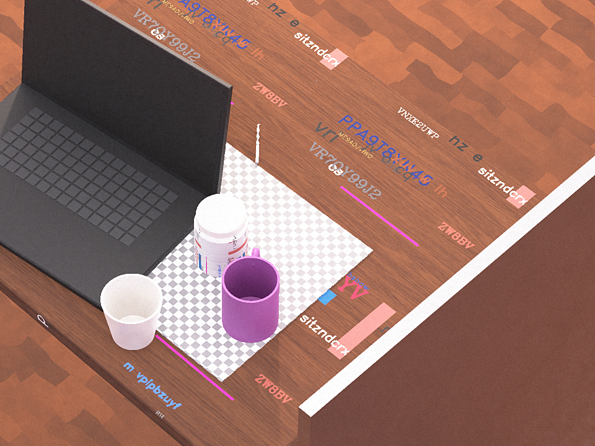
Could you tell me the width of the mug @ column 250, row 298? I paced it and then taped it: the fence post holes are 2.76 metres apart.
Looks like 0.07 metres.

